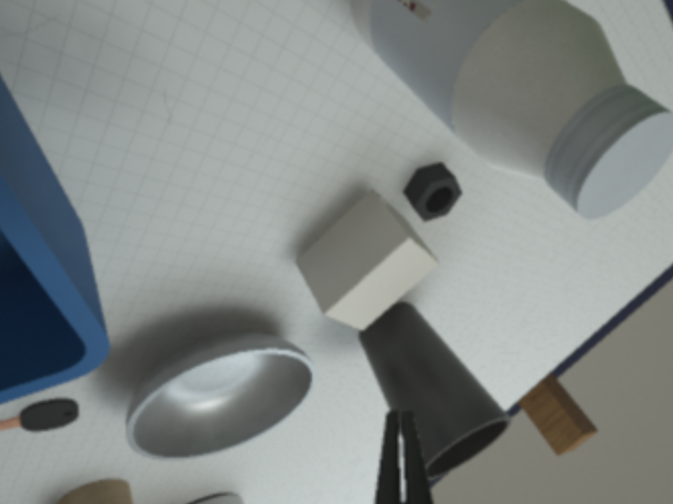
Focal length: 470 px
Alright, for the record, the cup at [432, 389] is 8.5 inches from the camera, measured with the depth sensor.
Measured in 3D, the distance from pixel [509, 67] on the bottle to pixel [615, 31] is 5.4 inches.
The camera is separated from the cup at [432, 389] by 8.5 inches.
